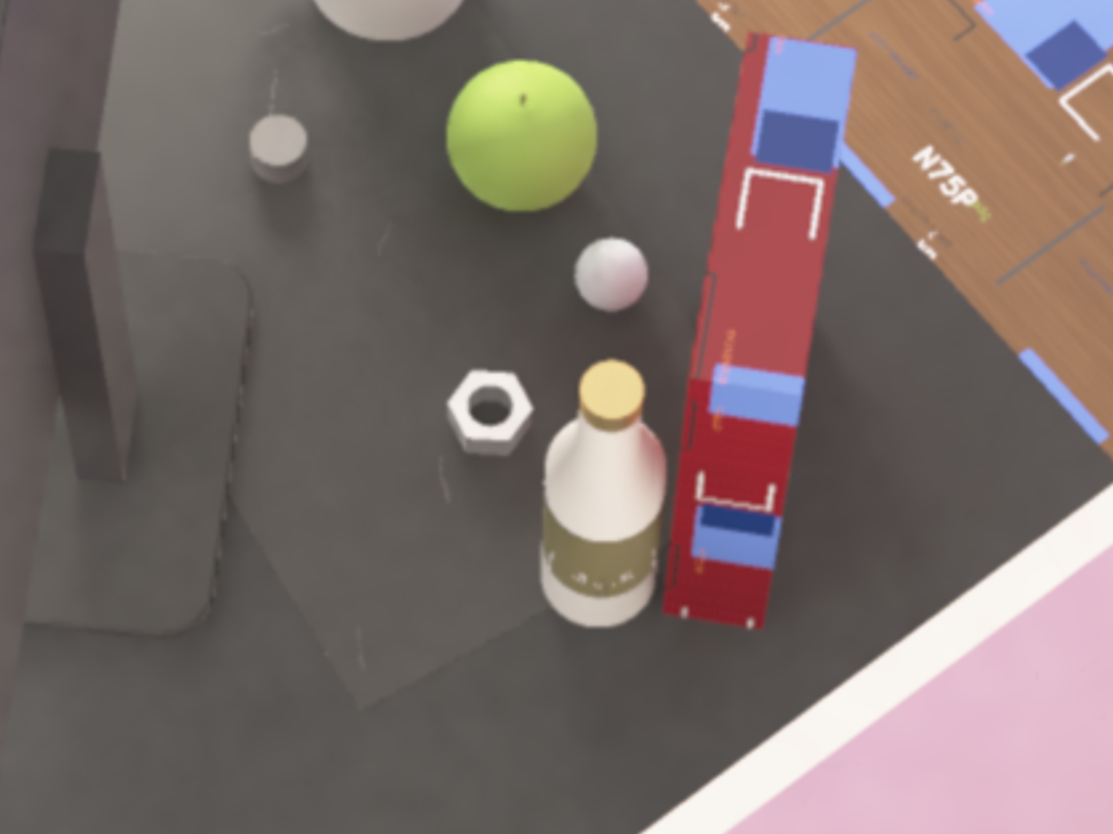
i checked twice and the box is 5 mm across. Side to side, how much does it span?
Roughly 5 centimeters. The 5 mm figure must have the wrong number or unit.
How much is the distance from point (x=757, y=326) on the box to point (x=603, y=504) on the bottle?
About 16 centimeters.
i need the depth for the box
About 209 centimeters.
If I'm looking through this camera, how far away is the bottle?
About 221 centimeters.
